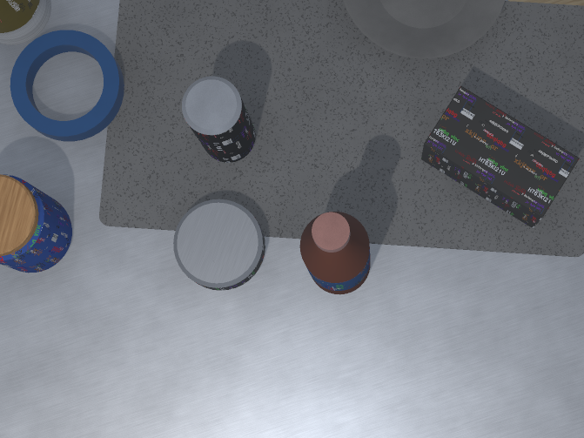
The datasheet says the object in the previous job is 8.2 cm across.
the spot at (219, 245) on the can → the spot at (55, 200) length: 16.7 cm
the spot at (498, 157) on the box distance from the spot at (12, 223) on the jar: 43.8 cm
